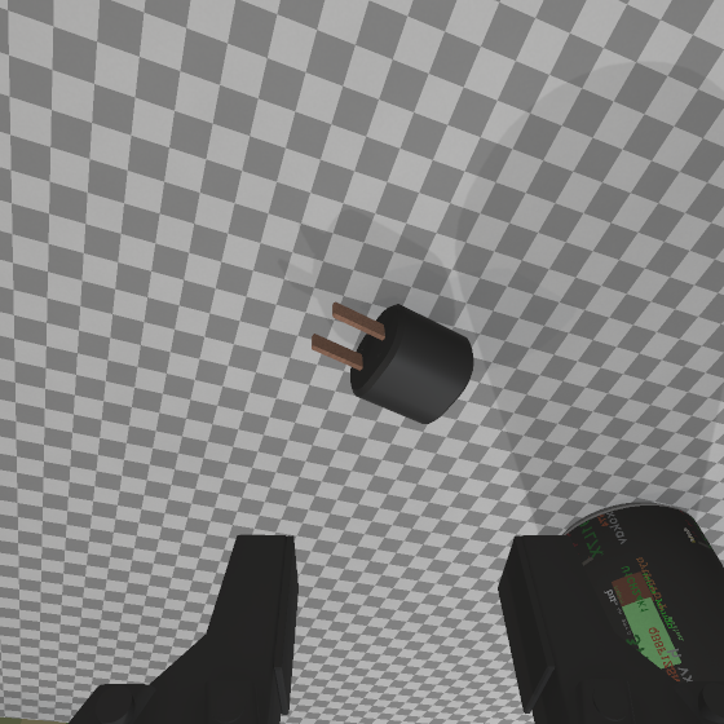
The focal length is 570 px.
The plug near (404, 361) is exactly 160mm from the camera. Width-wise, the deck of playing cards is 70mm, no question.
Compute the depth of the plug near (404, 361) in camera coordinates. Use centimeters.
According to the information above, 16 cm.
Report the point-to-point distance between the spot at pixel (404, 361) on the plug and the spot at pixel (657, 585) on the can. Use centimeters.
13.8 cm
